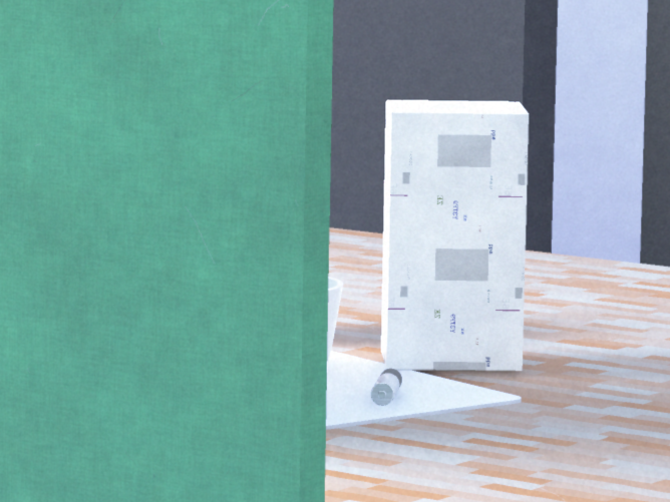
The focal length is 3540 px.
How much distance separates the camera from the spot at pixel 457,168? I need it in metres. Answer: approx. 2.27 meters
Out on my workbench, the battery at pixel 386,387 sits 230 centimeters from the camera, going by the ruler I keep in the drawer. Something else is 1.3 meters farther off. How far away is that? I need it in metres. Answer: 3.6 meters
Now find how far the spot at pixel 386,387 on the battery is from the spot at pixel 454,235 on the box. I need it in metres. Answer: approx. 0.16 meters
